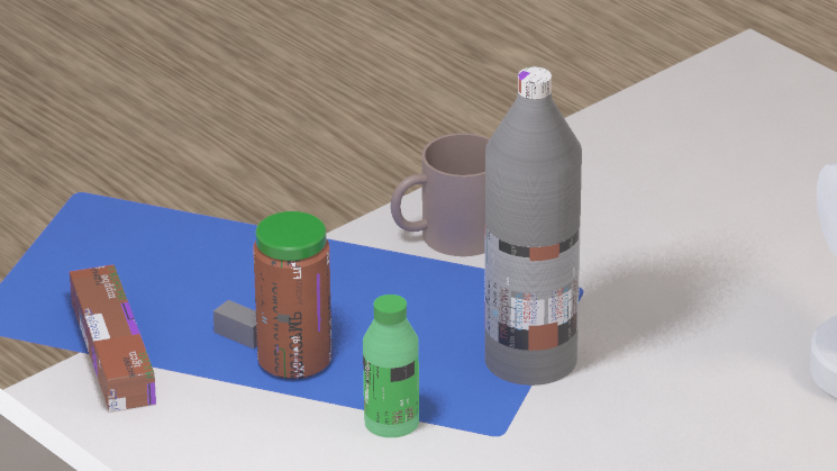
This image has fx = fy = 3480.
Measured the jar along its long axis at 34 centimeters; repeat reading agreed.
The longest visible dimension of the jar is 34 centimeters.
